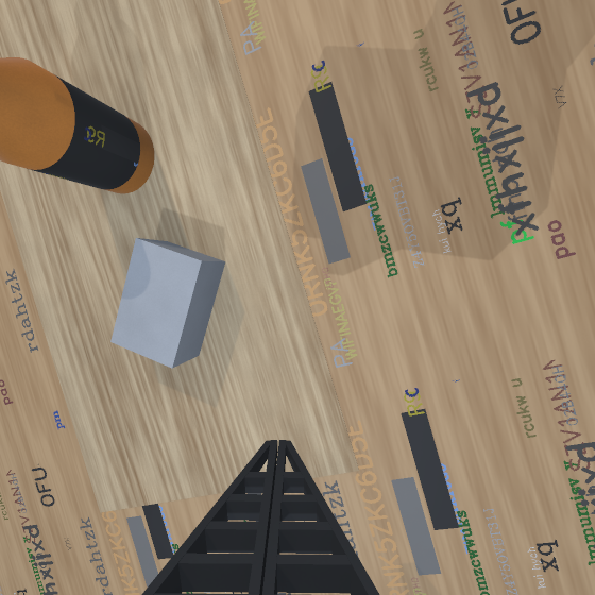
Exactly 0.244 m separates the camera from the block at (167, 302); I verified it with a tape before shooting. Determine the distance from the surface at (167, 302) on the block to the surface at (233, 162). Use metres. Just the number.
0.111
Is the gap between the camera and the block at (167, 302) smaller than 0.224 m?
No
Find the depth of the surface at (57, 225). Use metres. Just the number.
0.304
